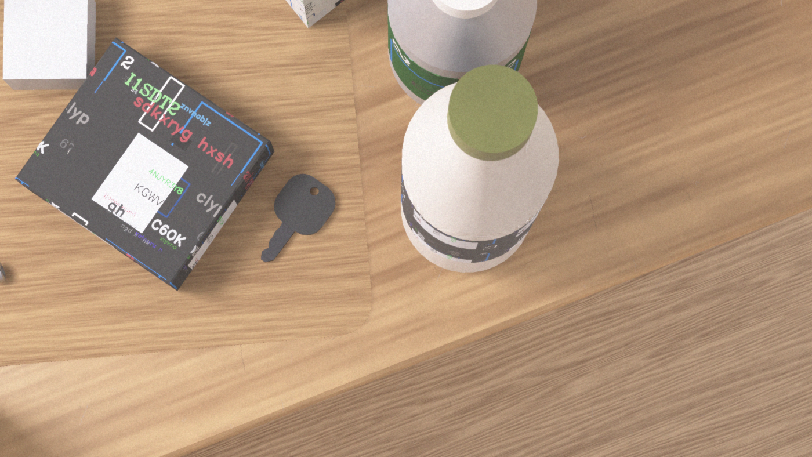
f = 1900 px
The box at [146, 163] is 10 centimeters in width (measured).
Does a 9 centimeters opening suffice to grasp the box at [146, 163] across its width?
no
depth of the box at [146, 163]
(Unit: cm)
96 centimeters
